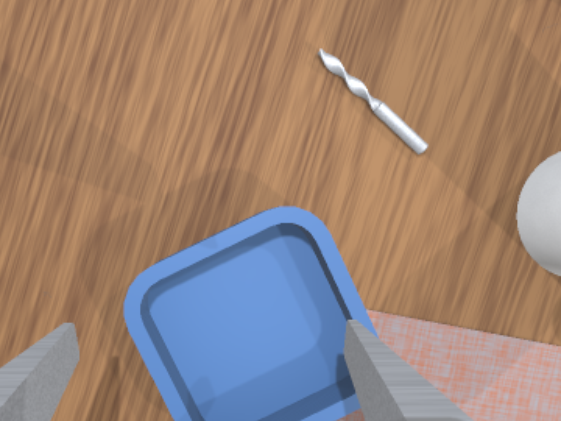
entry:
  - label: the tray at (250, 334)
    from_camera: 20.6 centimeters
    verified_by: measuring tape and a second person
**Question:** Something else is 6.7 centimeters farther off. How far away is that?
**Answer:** It works out to 27.3 centimeters.

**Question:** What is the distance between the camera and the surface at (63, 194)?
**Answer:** 19.8 centimeters.

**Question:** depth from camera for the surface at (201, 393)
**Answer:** That's 20.2 centimeters.

